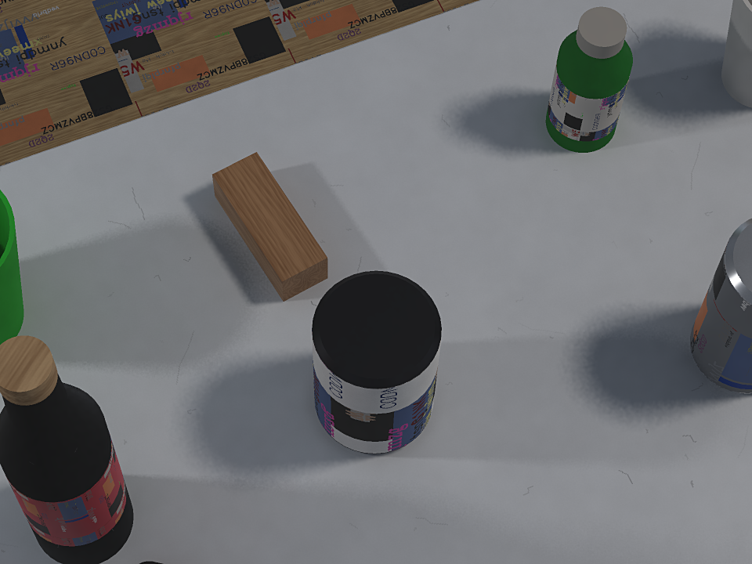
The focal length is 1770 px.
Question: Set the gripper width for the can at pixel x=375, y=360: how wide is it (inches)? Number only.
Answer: 2.8

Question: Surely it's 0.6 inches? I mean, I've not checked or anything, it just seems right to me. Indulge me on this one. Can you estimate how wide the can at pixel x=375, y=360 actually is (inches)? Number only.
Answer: 2.8

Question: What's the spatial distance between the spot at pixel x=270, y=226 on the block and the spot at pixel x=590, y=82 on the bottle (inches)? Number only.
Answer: 8.7

